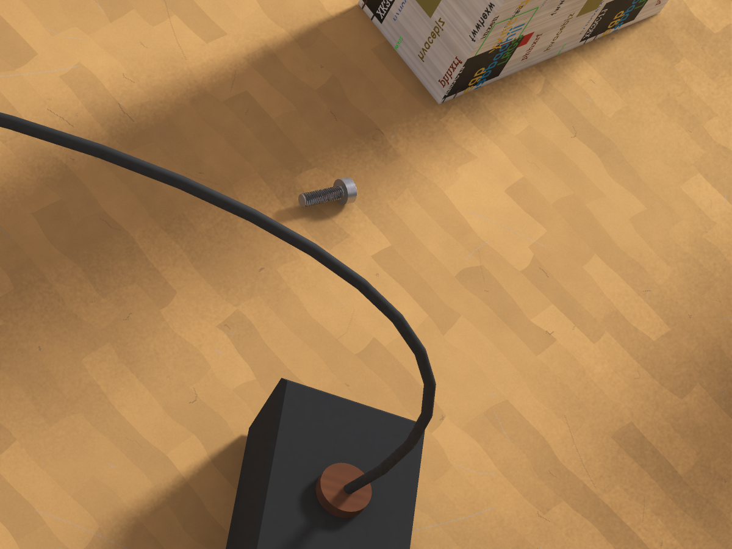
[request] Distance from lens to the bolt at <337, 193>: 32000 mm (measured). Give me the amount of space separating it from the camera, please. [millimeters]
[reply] Roughly 852 mm. The 32000 mm figure must have the wrong number or unit.
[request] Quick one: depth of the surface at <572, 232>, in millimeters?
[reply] Looks like 900 mm.
